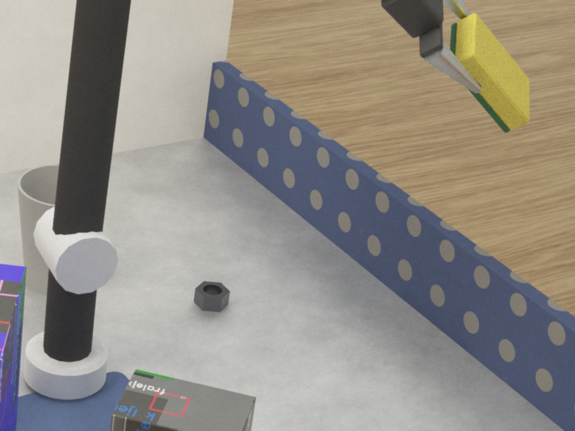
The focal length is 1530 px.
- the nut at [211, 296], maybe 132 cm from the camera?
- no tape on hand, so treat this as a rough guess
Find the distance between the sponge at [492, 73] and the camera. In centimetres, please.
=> 147
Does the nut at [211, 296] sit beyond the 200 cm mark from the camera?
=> nope
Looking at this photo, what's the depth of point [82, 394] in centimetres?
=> 144
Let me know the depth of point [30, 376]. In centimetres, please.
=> 144
